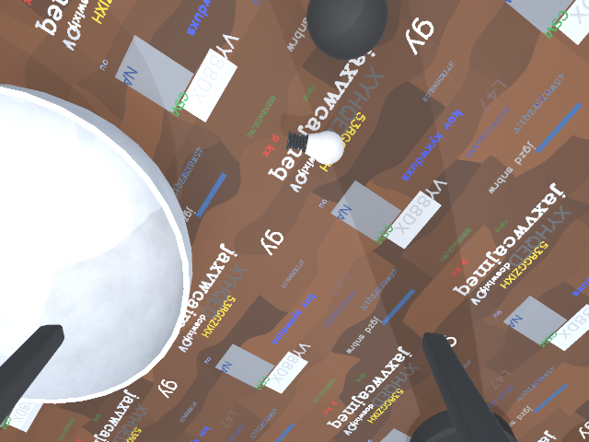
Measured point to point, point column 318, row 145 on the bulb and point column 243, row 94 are 6 centimeters apart.
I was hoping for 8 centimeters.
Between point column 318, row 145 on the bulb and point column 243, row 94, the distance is 6 centimeters.
